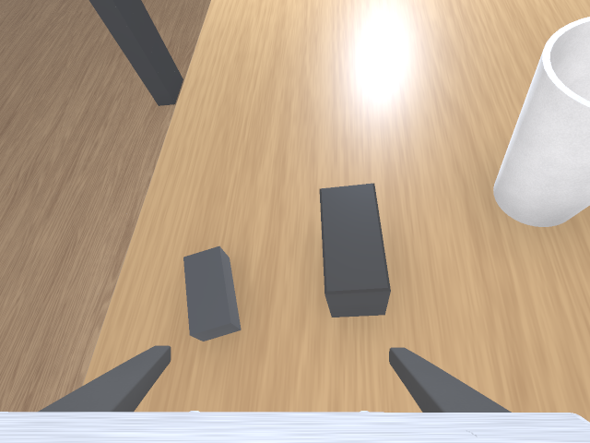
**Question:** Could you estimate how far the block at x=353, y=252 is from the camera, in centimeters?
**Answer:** ~17.4cm.

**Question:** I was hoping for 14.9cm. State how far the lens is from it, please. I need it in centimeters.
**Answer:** ~17.4cm.

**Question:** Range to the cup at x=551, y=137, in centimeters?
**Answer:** ~15.6cm.

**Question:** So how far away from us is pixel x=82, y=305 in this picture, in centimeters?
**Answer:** ~111.3cm.

